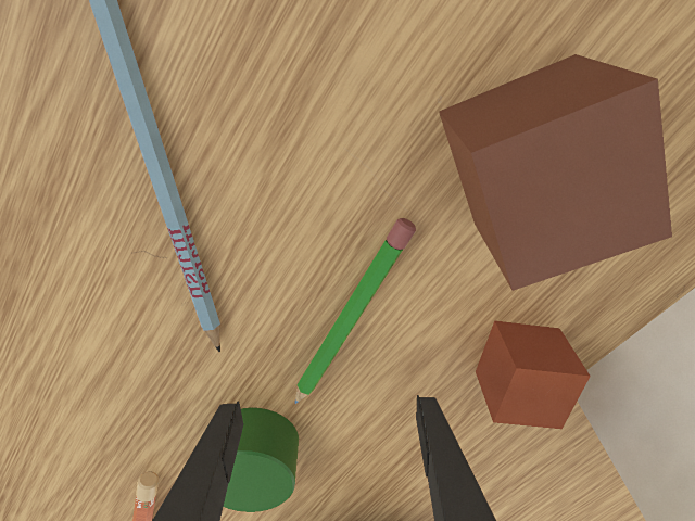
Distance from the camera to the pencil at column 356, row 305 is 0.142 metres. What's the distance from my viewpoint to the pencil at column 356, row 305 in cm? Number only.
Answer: 14.2
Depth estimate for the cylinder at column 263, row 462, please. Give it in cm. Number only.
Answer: 15.5
